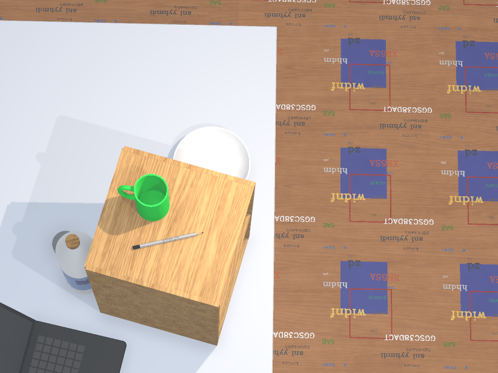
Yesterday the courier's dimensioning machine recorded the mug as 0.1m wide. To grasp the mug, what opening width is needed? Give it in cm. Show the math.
Physical span = 10.0 cm (given)
So the width is 10.0 cm.
